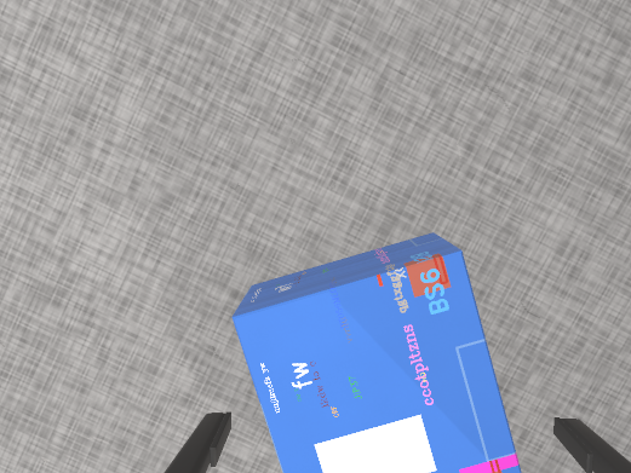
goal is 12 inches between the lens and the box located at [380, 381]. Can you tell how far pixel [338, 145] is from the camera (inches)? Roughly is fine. 9 inches
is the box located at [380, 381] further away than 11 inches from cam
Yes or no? no
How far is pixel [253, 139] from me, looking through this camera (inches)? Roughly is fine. 9 inches
